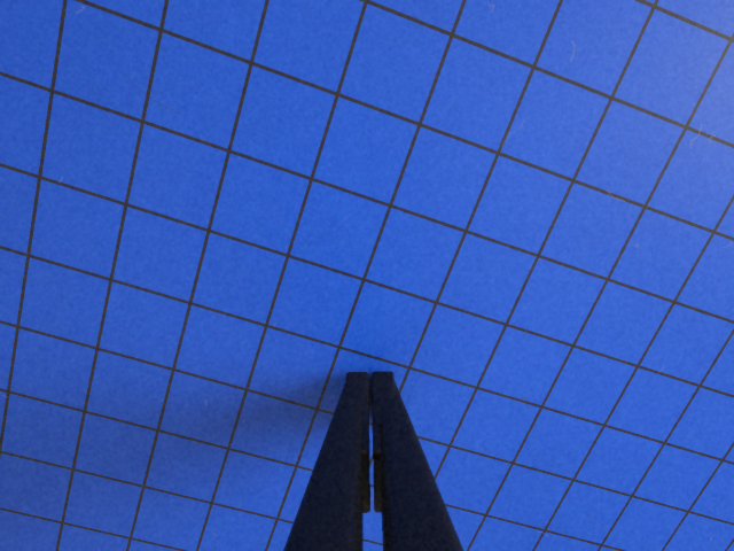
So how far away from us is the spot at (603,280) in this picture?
14.7 cm

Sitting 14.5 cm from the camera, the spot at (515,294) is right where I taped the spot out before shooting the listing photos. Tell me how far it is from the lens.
14.5 cm

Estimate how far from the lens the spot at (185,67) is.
12.3 cm

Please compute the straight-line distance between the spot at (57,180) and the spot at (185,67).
4.5 cm

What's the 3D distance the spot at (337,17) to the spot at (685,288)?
12.2 cm

